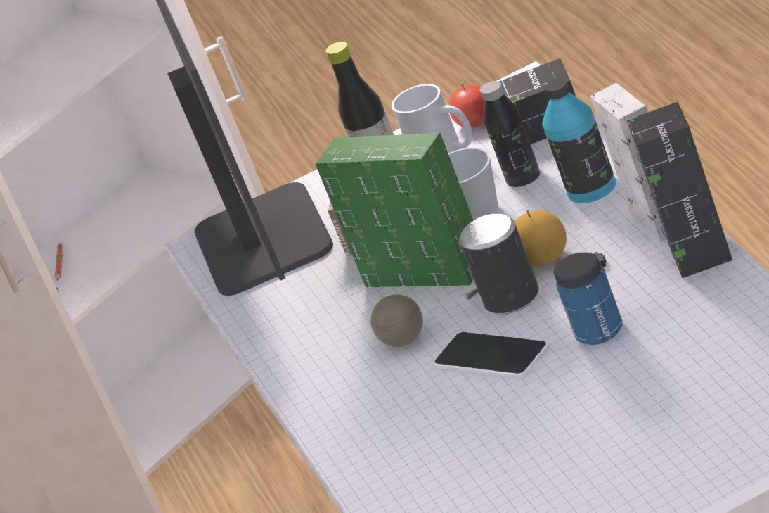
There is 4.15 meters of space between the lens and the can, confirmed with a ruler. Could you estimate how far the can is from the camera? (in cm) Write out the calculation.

Depth = 415.0 cm (given)
No estimate is needed, so the answer is 415.0 cm.
